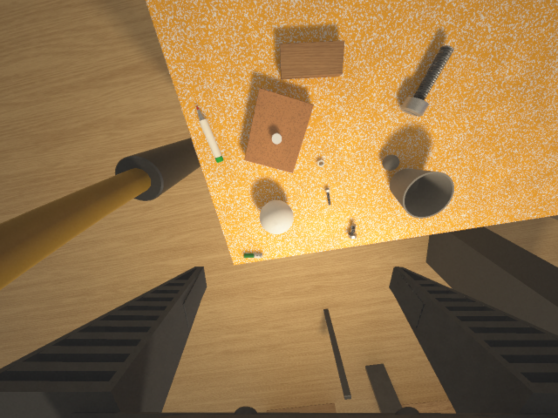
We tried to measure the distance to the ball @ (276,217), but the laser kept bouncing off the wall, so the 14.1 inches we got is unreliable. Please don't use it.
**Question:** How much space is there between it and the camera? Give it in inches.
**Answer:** 15.6 inches

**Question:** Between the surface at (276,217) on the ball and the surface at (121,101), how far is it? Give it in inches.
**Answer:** 50.3 inches

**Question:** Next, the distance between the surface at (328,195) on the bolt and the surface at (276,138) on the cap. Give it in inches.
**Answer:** 6.3 inches

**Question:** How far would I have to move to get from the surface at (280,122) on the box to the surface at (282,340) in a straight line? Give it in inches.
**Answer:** 82.9 inches

